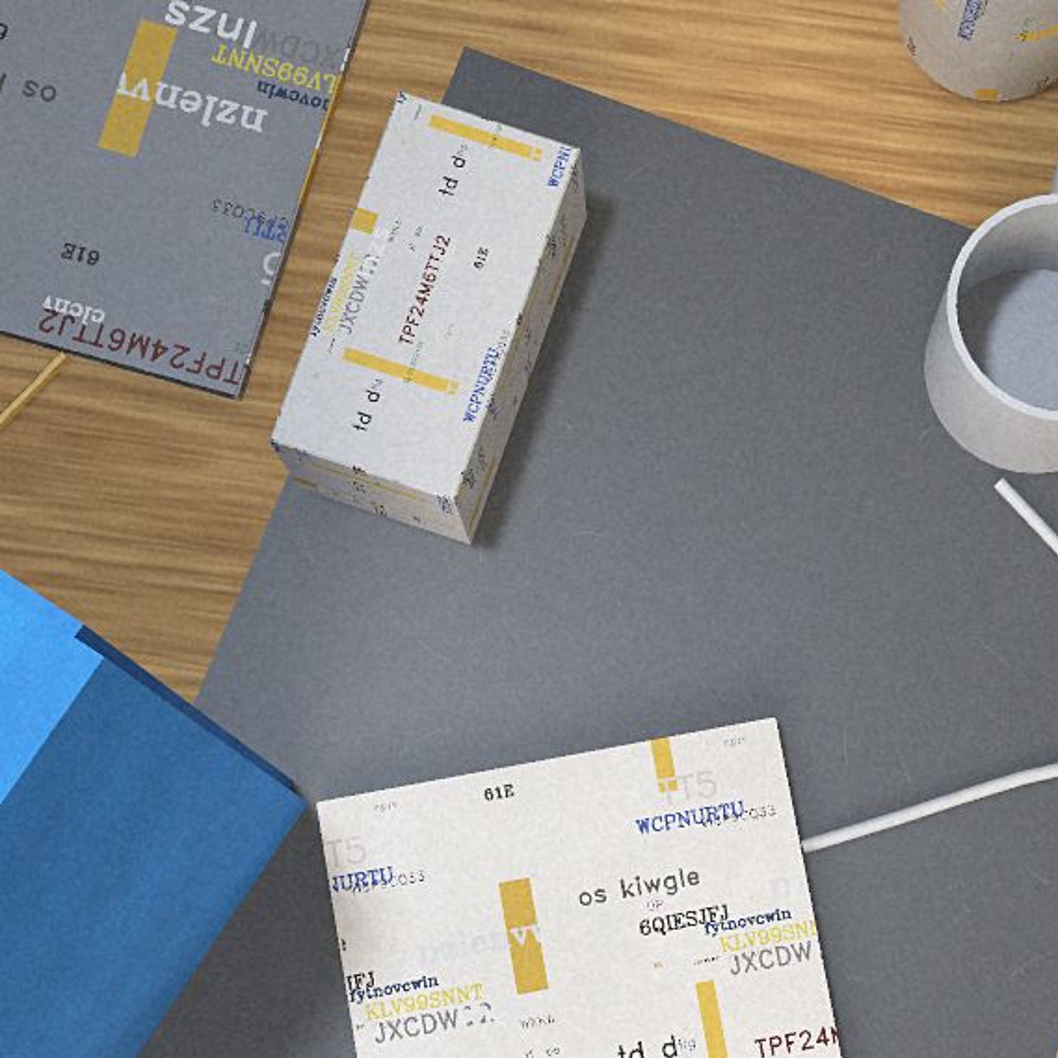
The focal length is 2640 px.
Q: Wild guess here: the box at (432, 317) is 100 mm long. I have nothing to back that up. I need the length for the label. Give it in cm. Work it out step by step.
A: Depth ≈ 88.0 cm
Endpoints: (364, 508), (500, 123)
Size in the image = √((500 - 364)² + (508 - 123)²) = 408 px
Actual size = depth · size in the image / focal length = 88.0 · 408 / 2640 = 13.6 cm
